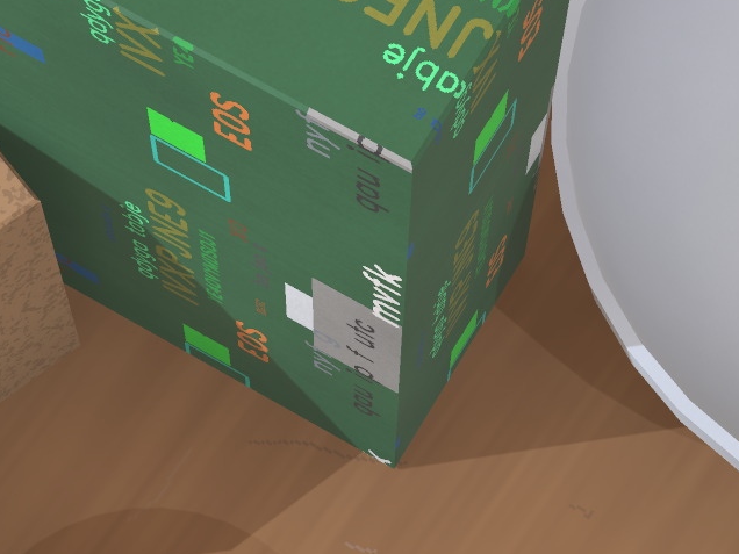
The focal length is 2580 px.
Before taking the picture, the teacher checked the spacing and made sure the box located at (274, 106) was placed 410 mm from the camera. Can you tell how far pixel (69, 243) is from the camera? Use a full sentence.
Measured from the camera, pixel (69, 243) is 535 mm away.

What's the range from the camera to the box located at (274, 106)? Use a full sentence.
The camera sees the box located at (274, 106) at a depth of 410 mm.

